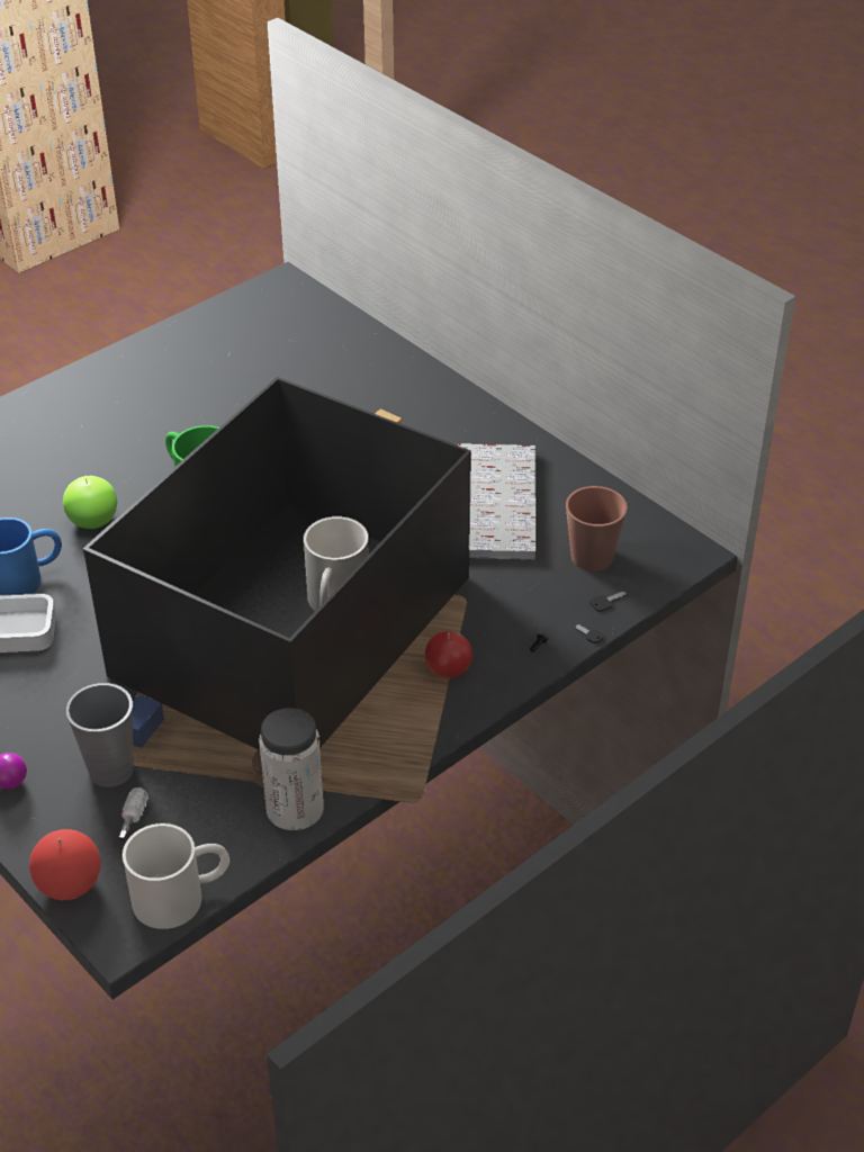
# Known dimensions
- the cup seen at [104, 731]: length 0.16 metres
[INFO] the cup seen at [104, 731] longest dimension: 0.16 metres.
